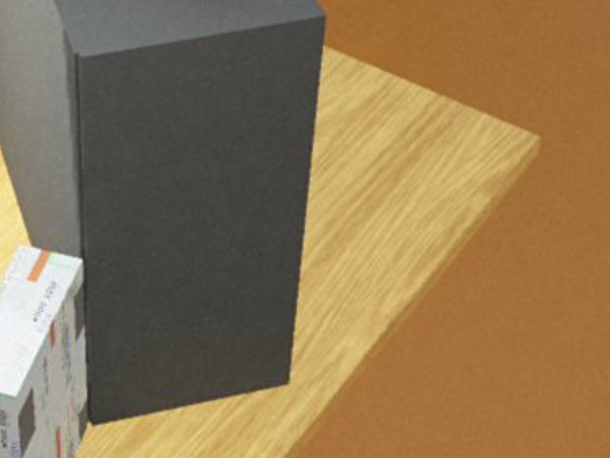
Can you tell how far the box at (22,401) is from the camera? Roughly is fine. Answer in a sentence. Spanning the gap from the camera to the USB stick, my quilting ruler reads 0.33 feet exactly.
The box at (22,401) has a depth from the camera of 4 feet.
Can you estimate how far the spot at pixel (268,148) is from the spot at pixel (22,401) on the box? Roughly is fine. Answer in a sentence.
In the real scene, the spot at pixel (22,401) on the box and the spot at pixel (268,148) are separated by 1 foot, point to point.
